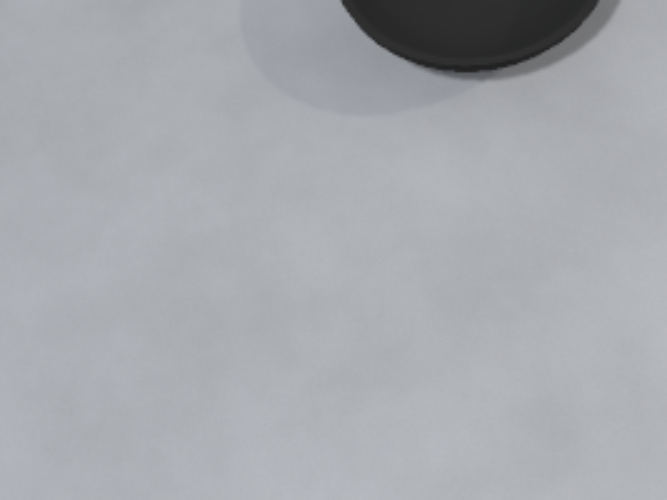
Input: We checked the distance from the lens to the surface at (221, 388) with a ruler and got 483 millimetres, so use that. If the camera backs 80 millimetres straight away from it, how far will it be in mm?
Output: 563 millimetres
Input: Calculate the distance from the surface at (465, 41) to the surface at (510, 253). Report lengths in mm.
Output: 104 millimetres
